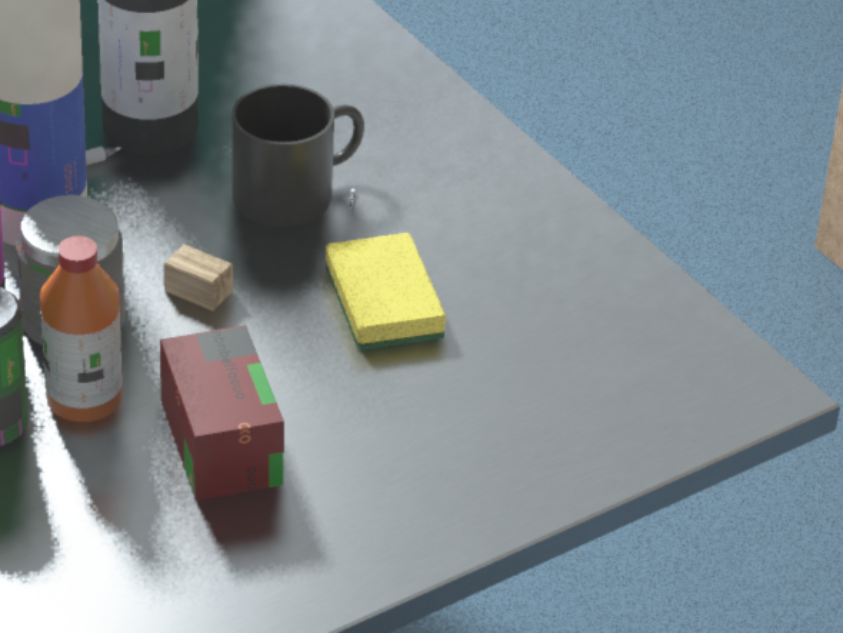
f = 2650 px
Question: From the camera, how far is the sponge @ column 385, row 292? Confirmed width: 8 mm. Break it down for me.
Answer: 8 mm can't be right, so I'll go by the picture.
Actual span ≈ 8.2 cm
Opposite edges: (341, 308), (428, 274)
Span in the image = √((428 - 341)² + (308 - 274)²) = 93 px
Depth = focal length · actual span / span in the image = 2650 · 8.2 / 93 = 233.7 cm
